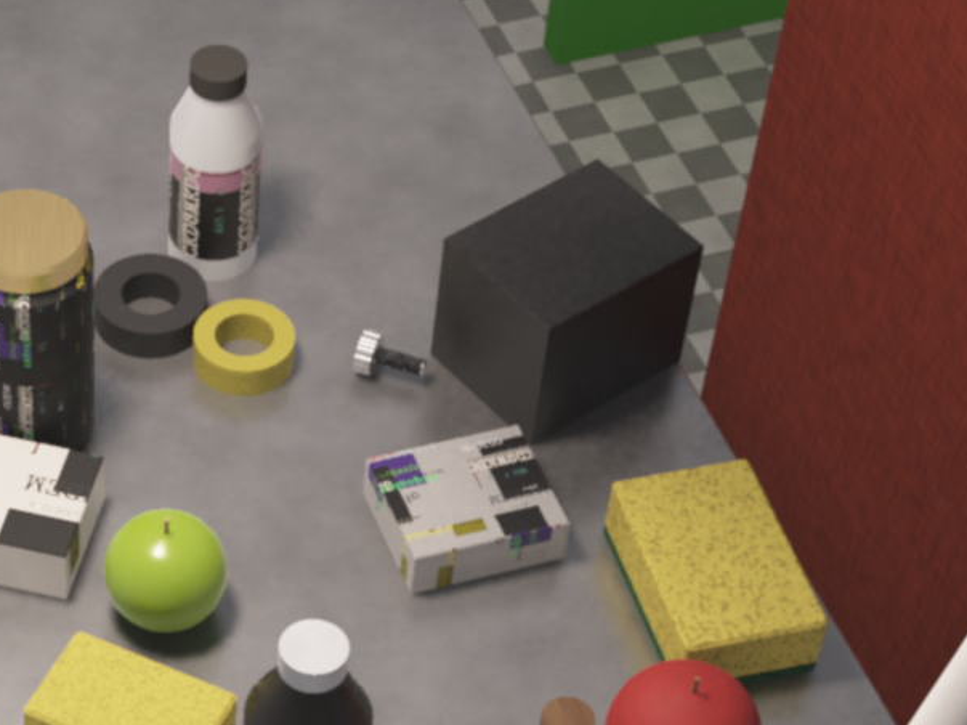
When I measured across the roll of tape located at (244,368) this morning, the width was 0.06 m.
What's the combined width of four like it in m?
0.24 m
